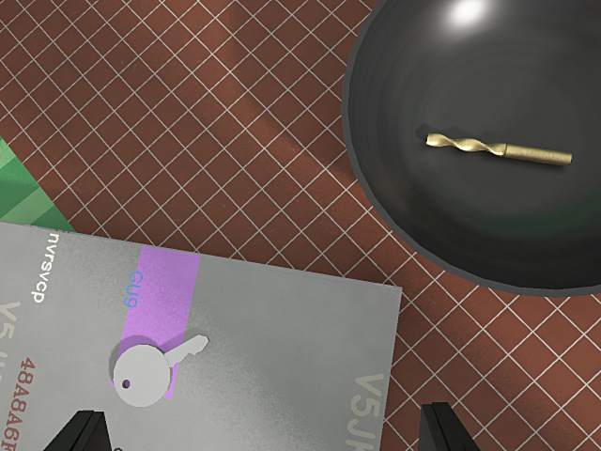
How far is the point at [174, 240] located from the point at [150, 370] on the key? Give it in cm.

6.6

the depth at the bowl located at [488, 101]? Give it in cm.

23.5

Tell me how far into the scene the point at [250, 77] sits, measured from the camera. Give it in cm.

26

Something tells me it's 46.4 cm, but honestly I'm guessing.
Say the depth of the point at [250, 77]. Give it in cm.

26

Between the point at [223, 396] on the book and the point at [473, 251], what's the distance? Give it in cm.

12.8

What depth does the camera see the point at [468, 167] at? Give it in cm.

23.1

